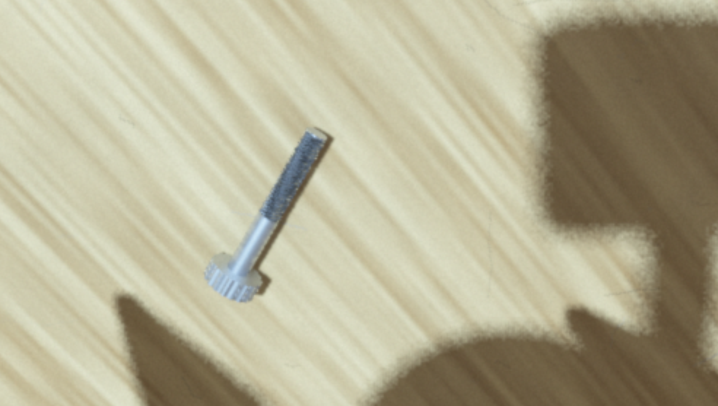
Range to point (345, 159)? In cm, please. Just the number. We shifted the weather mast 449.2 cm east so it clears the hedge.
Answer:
22.4
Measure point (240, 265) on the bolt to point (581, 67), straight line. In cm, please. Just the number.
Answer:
8.1
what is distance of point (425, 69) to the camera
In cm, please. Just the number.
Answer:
21.7
